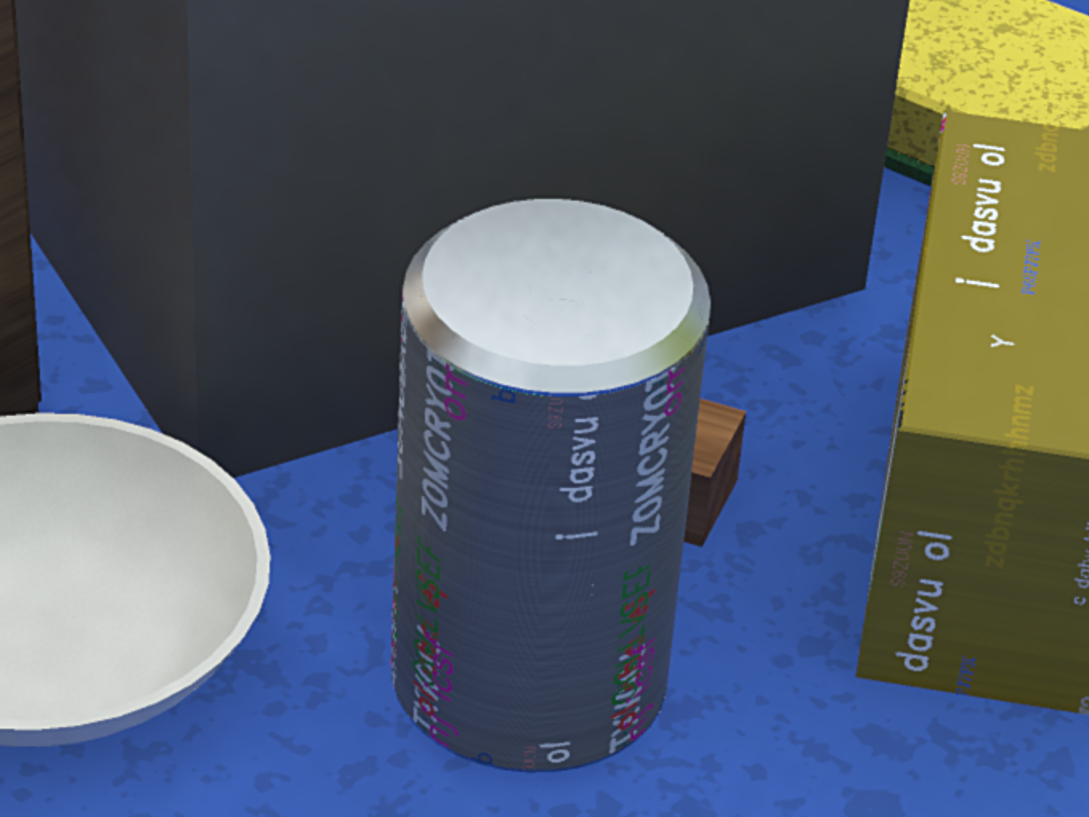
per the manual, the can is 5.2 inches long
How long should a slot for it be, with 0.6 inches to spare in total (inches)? That comes to 5.8 inches.
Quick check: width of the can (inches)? 2.5 inches wide.
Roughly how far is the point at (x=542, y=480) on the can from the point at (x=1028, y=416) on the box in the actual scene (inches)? 4.7 inches
